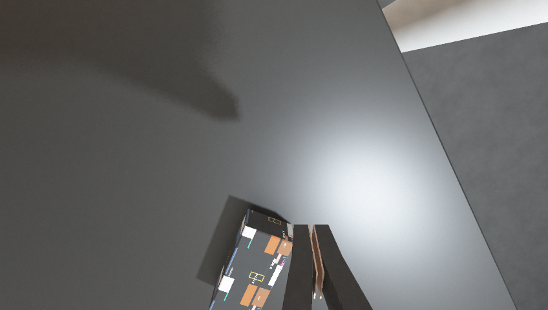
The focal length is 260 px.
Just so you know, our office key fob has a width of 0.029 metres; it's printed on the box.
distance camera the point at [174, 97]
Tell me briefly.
0.184 metres from the camera.

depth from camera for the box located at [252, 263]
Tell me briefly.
0.191 metres or so.

